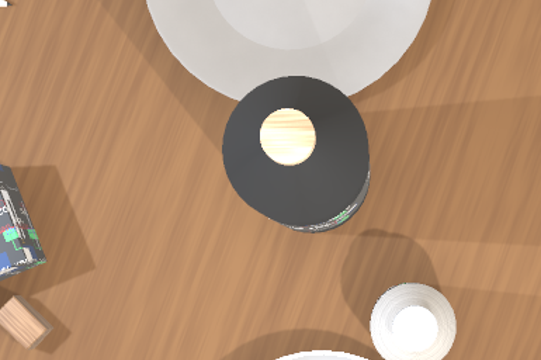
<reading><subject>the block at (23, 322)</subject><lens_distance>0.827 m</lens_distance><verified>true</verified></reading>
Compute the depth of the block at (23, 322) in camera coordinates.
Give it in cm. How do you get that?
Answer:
Depth = 82.7 cm, as given
There's nothing to calculate: the depth is 82.7 cm.
